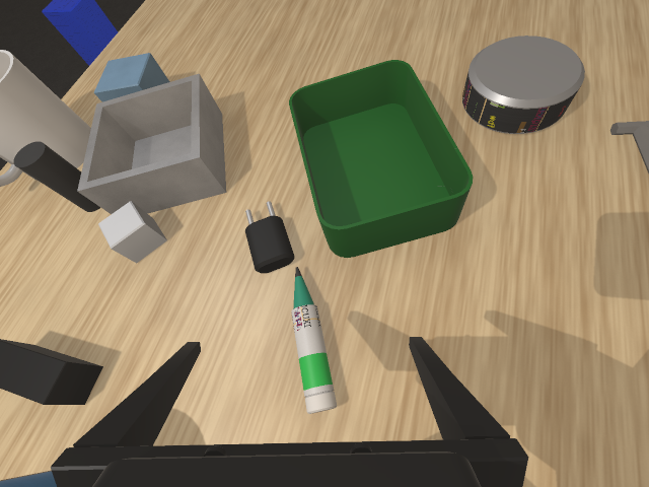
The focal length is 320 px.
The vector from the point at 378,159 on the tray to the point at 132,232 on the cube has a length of 21 centimeters.
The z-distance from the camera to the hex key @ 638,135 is 25 centimeters.
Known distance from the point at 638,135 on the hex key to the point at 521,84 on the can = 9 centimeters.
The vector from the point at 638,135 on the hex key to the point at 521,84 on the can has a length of 9 centimeters.
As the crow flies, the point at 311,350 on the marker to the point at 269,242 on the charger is 8 centimeters.
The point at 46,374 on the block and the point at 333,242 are 20 centimeters apart.
